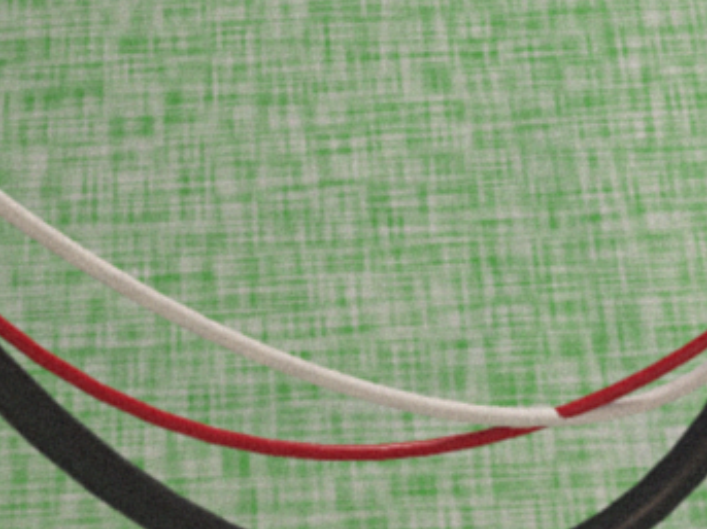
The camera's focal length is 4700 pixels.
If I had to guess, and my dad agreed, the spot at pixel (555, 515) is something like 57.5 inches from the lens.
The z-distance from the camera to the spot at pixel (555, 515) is 58.8 inches.
